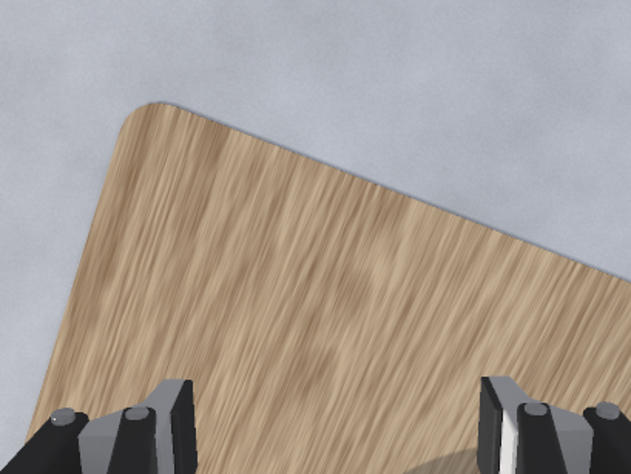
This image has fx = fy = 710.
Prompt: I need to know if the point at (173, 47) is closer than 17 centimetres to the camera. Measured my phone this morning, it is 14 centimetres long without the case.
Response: No.

